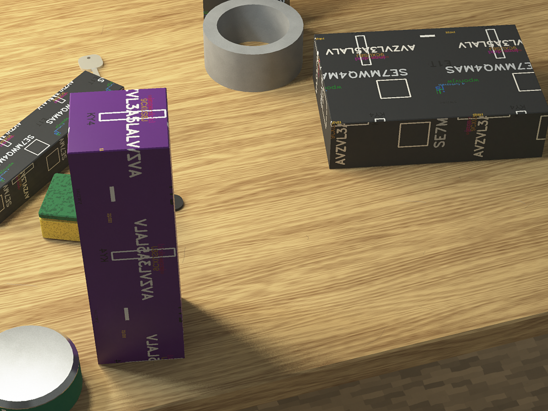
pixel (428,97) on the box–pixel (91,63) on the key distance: 0.369m
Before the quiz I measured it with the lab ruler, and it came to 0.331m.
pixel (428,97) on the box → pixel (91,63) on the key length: 0.331m
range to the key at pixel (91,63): 1.174m
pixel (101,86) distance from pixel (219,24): 0.14m
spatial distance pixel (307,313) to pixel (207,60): 0.319m
